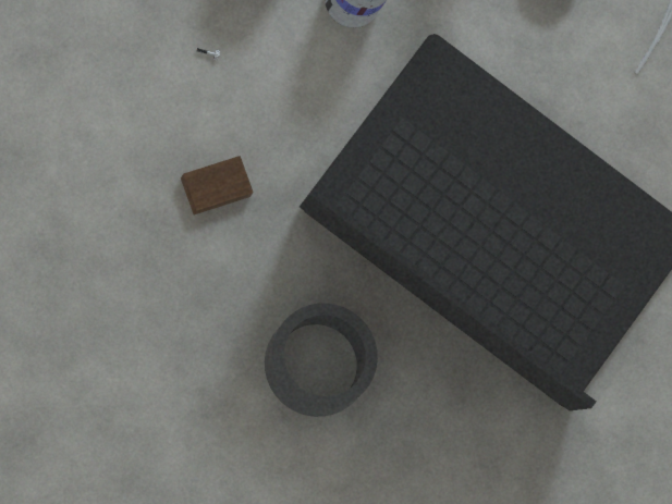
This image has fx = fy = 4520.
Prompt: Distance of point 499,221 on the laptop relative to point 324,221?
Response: approximately 0.18 meters

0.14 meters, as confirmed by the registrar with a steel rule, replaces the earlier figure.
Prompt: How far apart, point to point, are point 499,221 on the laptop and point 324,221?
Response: 0.14 meters

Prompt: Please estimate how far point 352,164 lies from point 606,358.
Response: approximately 0.23 meters

